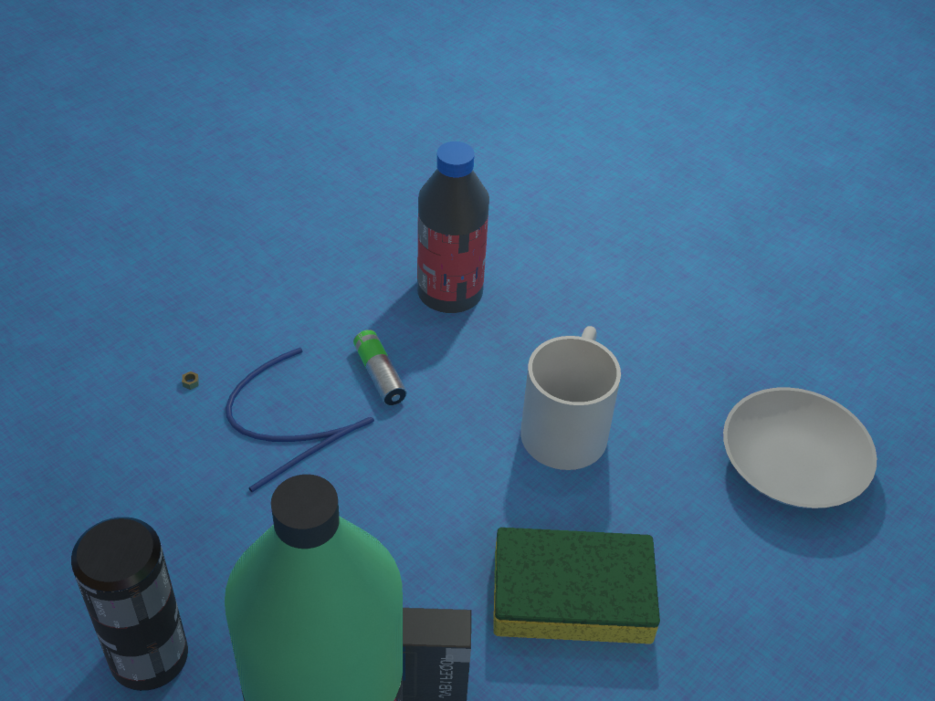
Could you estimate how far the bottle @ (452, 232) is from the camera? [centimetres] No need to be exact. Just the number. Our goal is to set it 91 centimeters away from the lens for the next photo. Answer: 99
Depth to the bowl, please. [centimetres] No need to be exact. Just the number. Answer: 96
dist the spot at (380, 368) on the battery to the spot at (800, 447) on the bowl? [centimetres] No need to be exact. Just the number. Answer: 34
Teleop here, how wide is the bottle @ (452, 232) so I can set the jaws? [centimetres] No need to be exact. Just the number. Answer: 6
